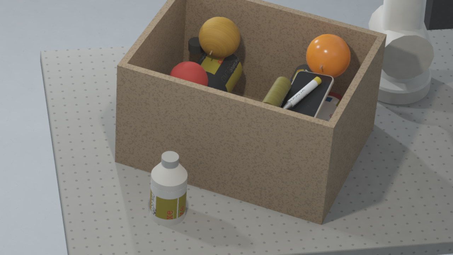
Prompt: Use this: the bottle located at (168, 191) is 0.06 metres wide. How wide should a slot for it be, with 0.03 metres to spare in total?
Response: 0.09 metres

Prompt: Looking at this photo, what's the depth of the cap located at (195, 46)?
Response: 3.05 metres

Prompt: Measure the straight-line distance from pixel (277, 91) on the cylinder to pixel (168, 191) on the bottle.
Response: 0.26 metres

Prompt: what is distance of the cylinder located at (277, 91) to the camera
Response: 2.9 metres

